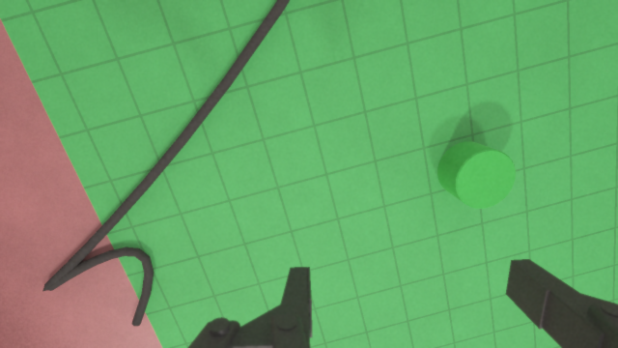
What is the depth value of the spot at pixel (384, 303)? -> about 0.238 metres
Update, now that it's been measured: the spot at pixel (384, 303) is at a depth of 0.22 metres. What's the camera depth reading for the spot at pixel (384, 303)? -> 0.22 metres
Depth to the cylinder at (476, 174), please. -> about 0.174 metres
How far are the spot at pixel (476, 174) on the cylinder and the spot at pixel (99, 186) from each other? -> about 0.203 metres
